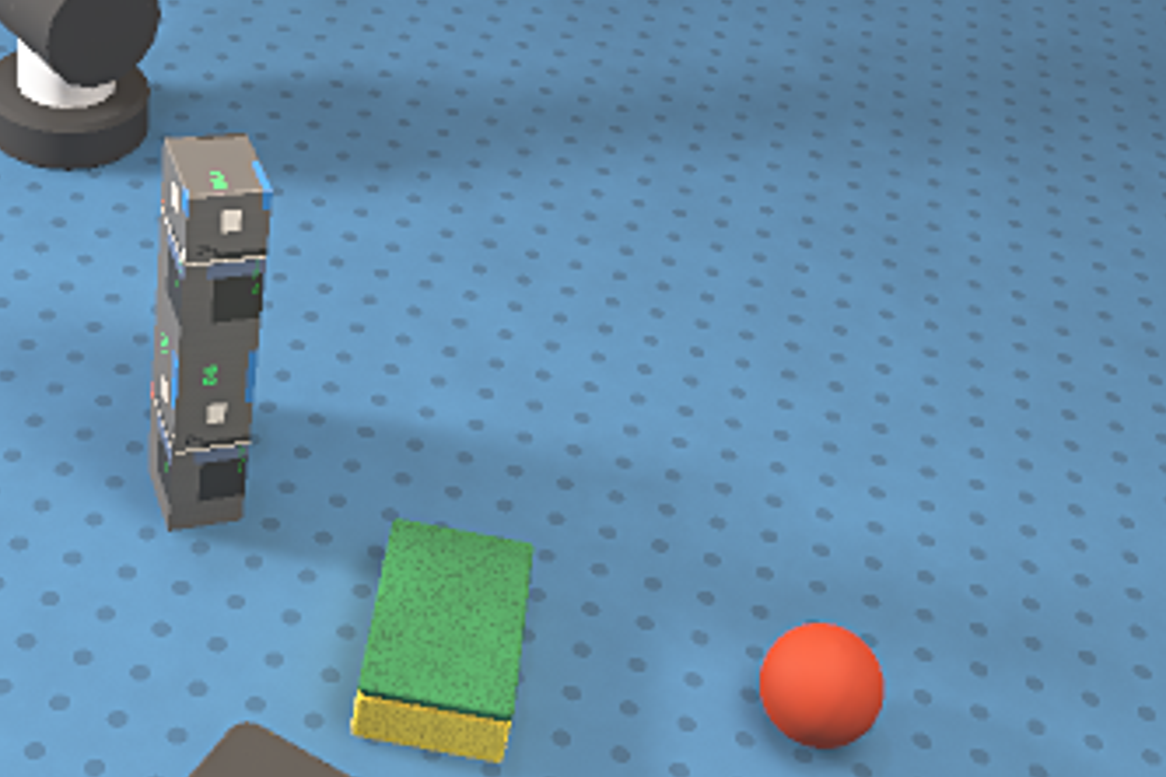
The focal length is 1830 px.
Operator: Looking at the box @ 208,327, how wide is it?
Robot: 4.9 centimeters.
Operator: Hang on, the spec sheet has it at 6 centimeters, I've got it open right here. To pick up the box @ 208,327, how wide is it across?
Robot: 6 centimeters.
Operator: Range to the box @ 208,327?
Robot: 103.3 centimeters.
